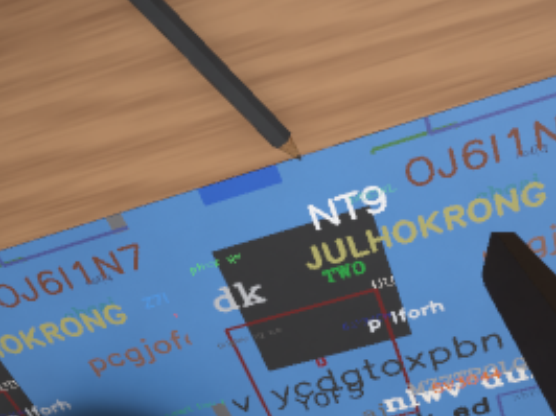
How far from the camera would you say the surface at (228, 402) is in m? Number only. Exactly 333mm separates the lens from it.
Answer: 0.333
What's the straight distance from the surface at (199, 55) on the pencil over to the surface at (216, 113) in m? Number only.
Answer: 0.03
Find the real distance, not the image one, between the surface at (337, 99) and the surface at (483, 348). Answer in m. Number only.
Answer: 0.156
